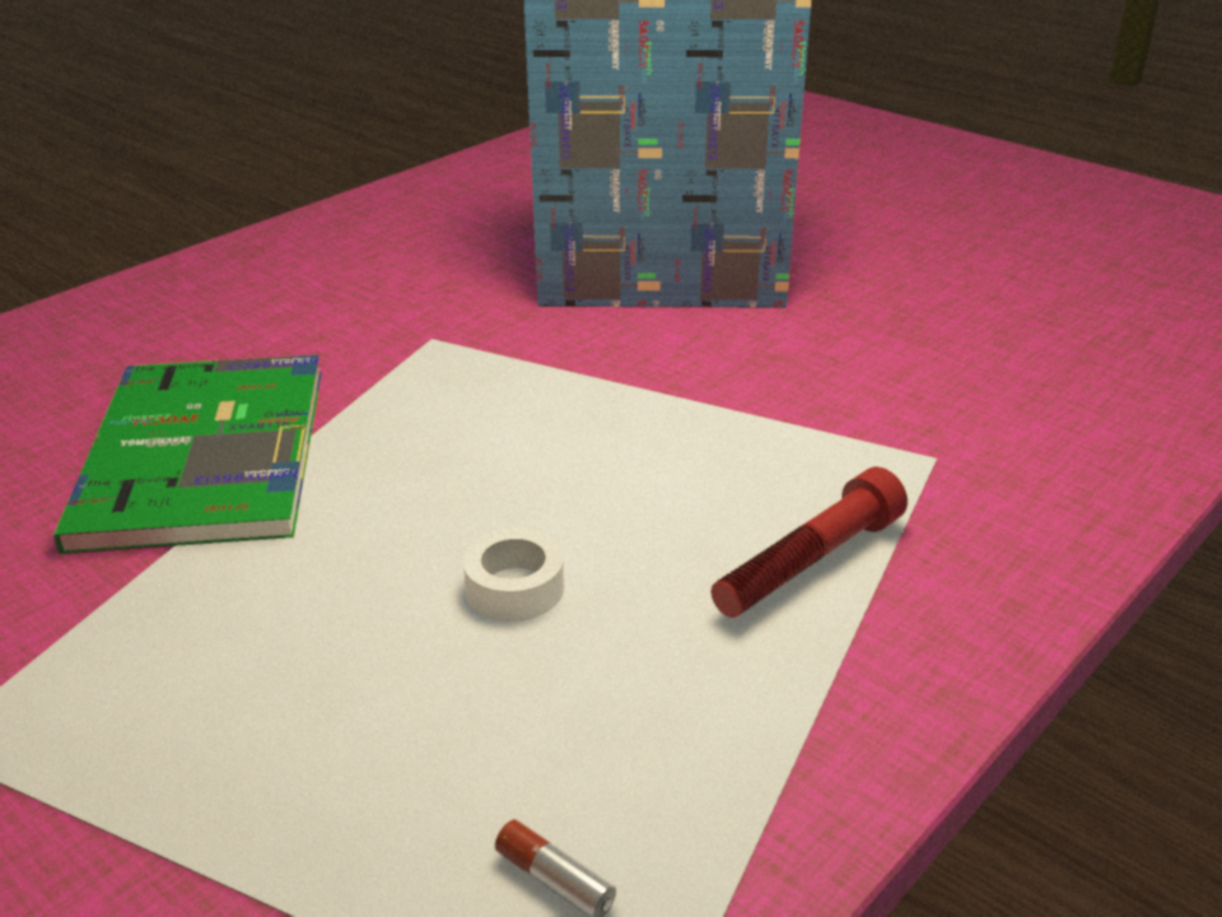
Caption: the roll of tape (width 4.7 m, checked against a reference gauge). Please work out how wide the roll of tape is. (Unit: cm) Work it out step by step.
4.7 m can't be right, so I'll go by the picture.
Depth ≈ 60.1 cm
Opposite edges: (465, 576), (563, 573)
Size in the image = √((563 - 465)² + (576 - 573)²) = 98 px
Focal length ≈ 1250 px
Physical size = depth · size in the image / focal length = 60.1 · 98 / 1250 = 4.7 cm
